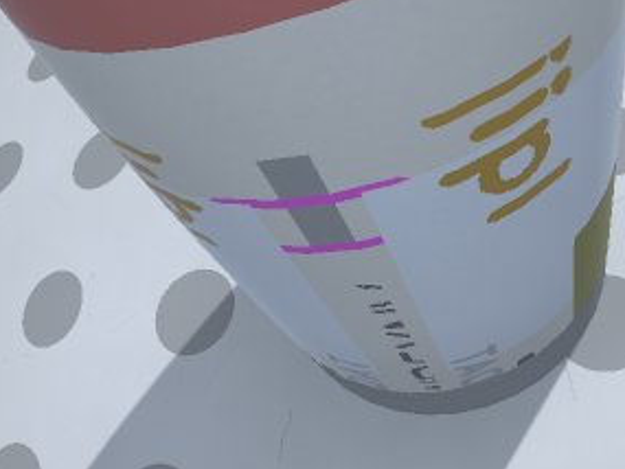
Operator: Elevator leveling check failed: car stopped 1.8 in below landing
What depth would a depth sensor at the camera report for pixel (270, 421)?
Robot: 5.4 in
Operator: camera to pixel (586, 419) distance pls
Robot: 4.5 in
